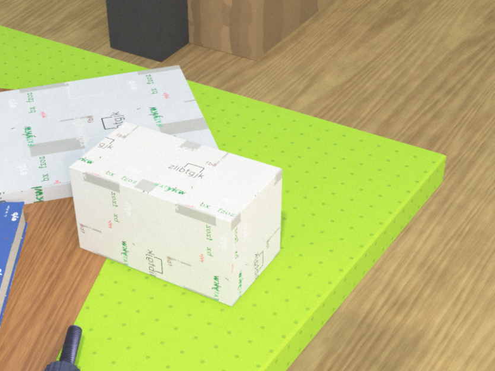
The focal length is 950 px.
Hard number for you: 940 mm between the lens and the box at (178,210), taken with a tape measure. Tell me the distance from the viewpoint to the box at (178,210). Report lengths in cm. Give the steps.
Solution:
Depth ≈ 94.0 cm (as stated)
There's nothing to calculate: the depth is 94.0 cm.
